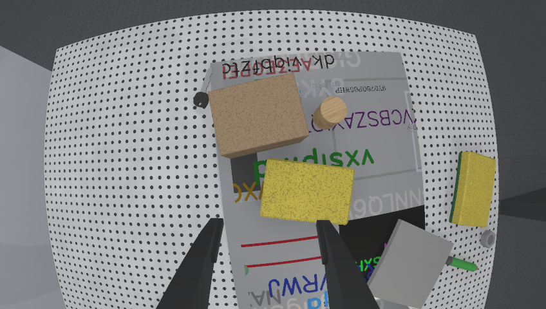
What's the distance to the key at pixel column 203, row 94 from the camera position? 29.7 cm
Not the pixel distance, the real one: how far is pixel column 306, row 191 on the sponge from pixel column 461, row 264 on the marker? 27.7 cm
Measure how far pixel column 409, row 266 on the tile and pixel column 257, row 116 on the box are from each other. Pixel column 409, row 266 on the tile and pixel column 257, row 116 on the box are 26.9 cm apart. 26.9 cm
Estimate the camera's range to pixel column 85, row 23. 109.6 cm
